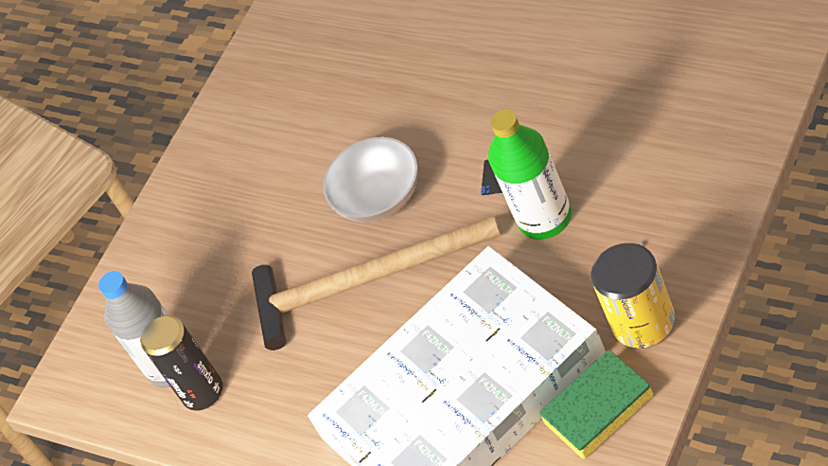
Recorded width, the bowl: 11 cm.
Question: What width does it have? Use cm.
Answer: 11 cm

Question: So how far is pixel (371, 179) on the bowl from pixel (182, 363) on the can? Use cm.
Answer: 33 cm

